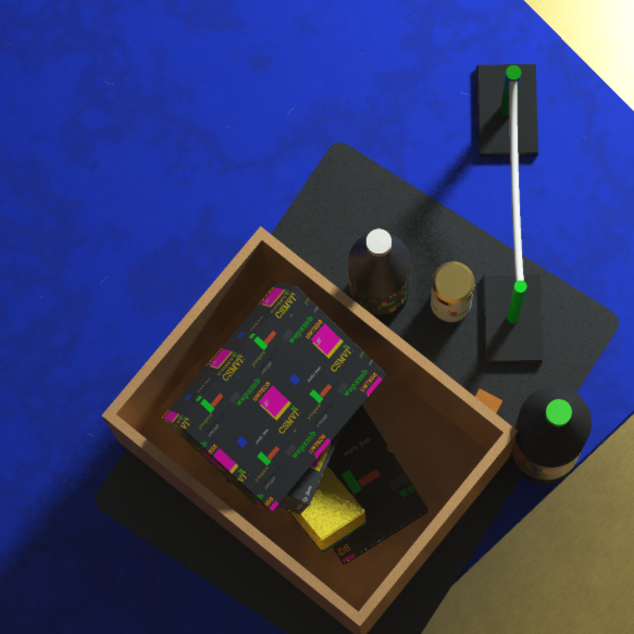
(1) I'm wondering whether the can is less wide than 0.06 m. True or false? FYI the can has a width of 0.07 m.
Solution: false
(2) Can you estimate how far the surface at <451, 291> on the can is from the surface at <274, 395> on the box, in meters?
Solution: It comes to 0.41 m.
